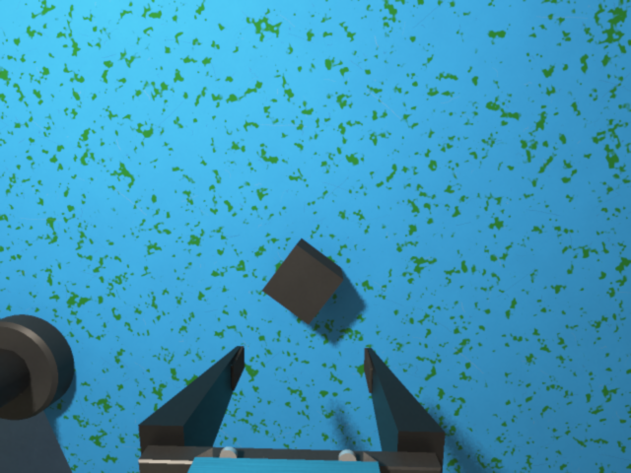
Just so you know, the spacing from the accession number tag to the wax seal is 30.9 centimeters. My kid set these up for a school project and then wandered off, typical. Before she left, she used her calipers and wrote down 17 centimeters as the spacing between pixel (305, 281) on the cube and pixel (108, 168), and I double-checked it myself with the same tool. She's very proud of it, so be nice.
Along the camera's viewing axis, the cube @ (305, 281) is 19.2 centimeters out.
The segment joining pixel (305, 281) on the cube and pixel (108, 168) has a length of 17 centimeters.
